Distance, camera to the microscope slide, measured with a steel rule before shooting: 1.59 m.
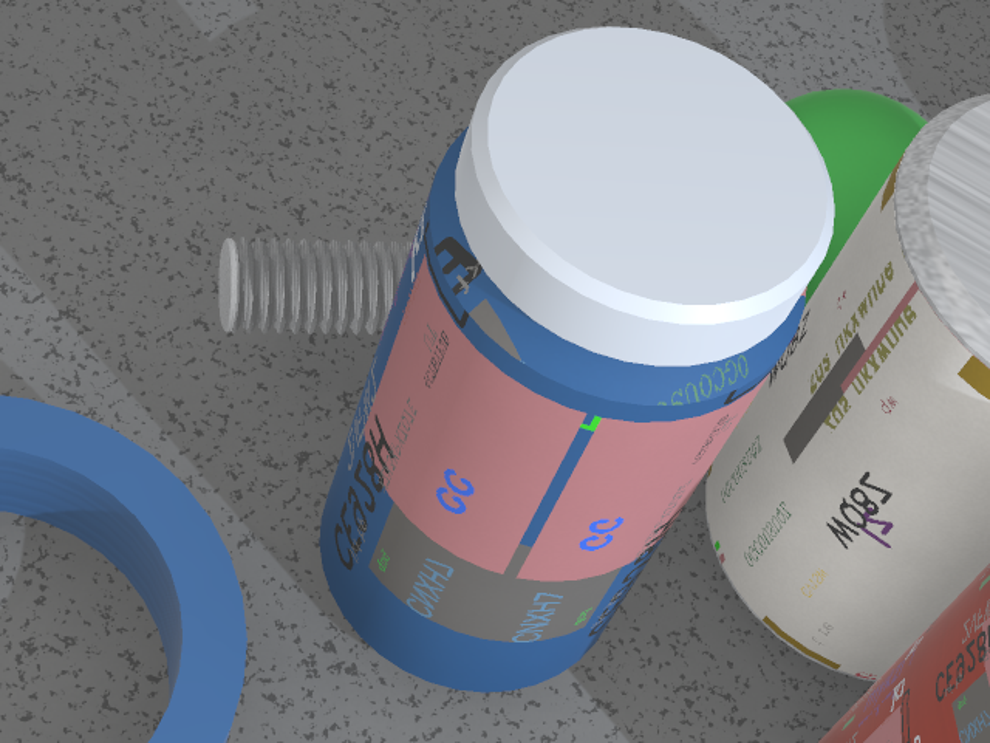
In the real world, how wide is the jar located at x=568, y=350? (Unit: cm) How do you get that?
Distance ≈ 31.0 cm
Endpoints: (404, 269), (716, 453)
Span in pixels = √((716 - 404)² + (453 - 269)²) = 362 px
Focal length ≈ 1900 px
True span = distance · span in pixels / focal length = 31.0 · 362 / 1900 = 5.9 cm
